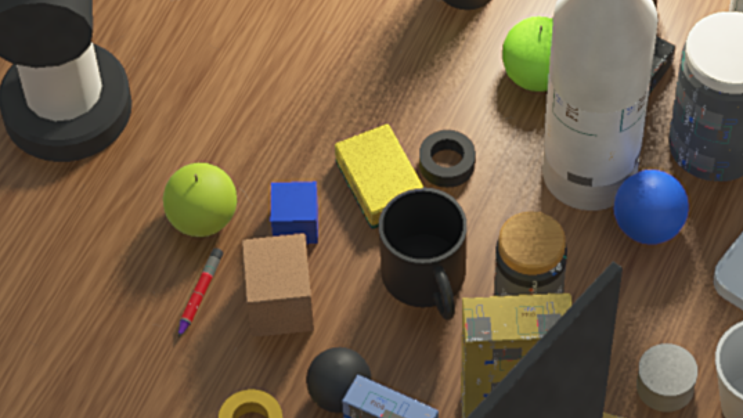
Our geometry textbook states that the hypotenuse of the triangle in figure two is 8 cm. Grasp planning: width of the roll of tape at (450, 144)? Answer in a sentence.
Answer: The width of the roll of tape at (450, 144) is 5 cm.
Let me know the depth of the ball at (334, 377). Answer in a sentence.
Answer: The camera depth at the ball at (334, 377) is 186 cm.
